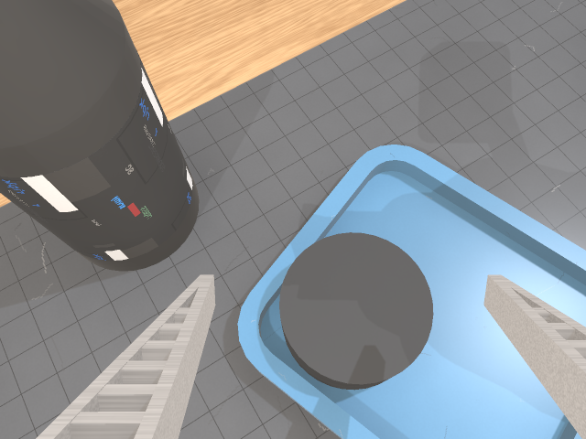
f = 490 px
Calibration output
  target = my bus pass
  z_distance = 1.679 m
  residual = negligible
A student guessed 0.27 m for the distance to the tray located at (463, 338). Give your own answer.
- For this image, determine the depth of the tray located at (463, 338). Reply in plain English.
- I'd say 0.197 m.
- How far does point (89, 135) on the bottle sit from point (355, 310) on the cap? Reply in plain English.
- roughly 0.104 m
